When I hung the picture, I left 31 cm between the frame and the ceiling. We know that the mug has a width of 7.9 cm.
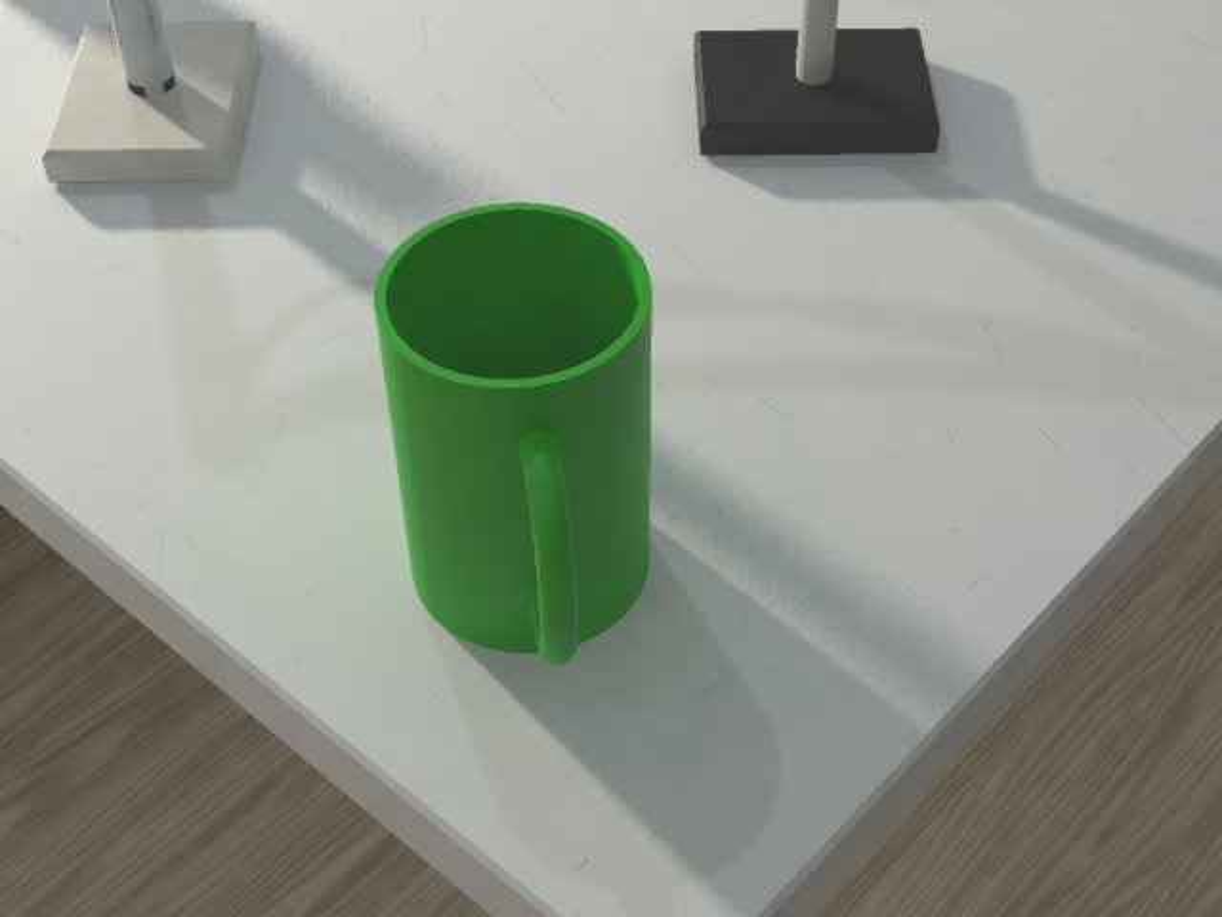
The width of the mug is 7.9 cm.
